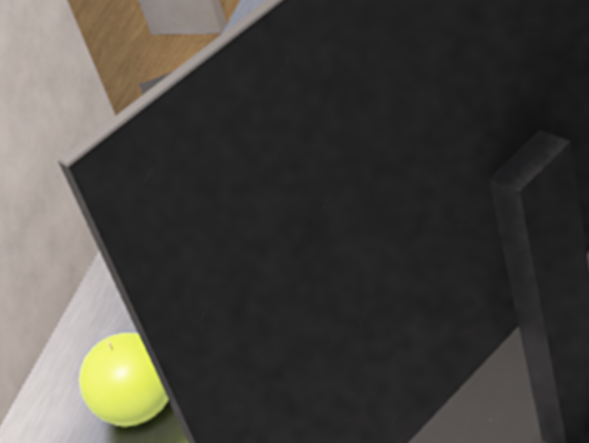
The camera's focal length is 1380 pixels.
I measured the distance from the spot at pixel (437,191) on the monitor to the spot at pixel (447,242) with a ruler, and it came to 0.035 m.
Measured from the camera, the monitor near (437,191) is 0.704 m away.
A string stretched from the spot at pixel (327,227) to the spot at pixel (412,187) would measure 0.06 m.
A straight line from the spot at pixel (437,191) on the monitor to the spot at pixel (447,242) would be 0.035 m long.
